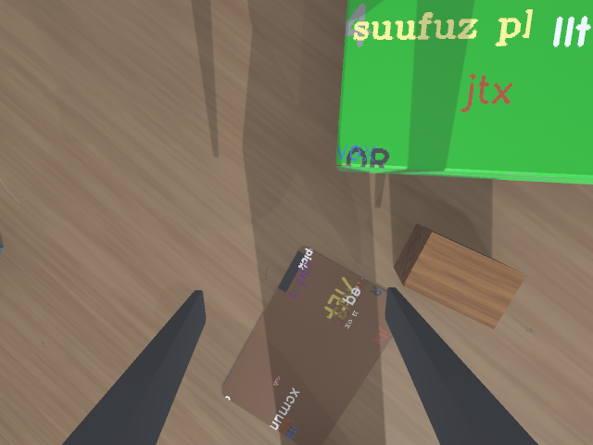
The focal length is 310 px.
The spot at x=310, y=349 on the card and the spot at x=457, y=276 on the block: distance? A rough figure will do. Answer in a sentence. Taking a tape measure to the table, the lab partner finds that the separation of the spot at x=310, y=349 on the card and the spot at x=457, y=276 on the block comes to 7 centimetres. Measured point to point, the spot at x=310, y=349 on the card and the spot at x=457, y=276 on the block are 7 centimetres apart.
